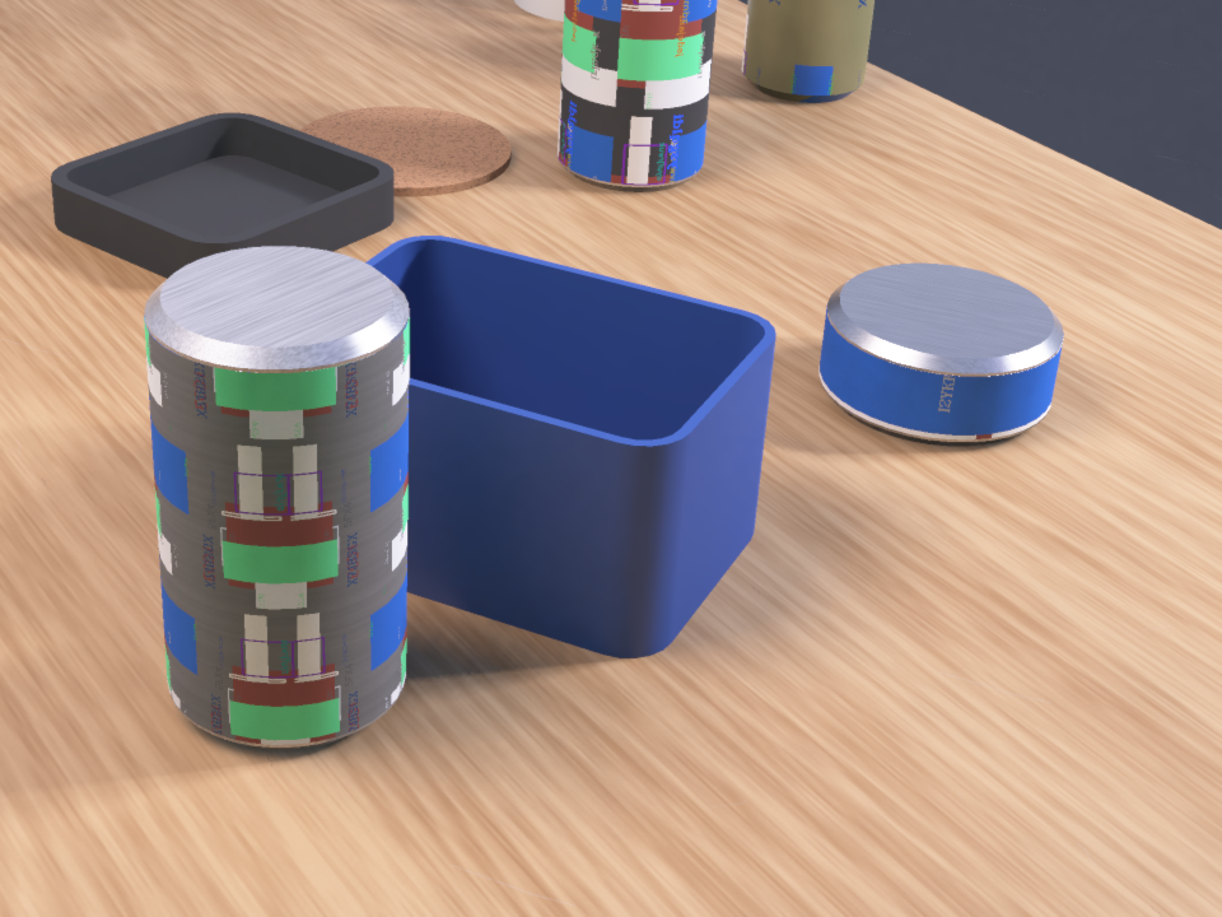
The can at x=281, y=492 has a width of 0.064 m.
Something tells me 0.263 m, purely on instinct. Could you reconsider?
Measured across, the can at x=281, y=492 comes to 0.064 m.
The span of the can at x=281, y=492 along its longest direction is 0.133 m.
